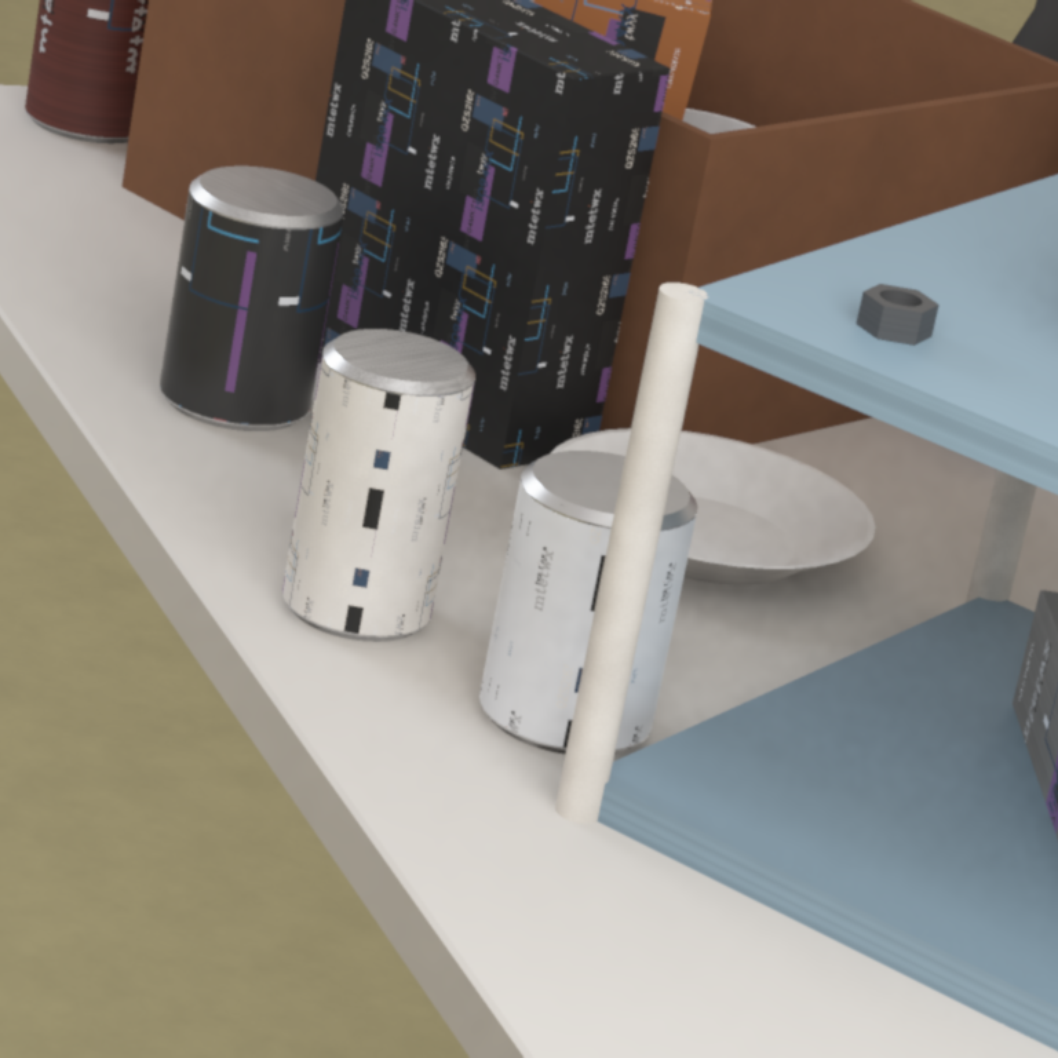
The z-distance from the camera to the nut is 1.64 metres.
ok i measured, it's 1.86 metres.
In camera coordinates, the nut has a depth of 1.86 metres.
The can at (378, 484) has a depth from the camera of 2.07 metres.
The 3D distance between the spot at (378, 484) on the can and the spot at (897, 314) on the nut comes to 0.32 metres.
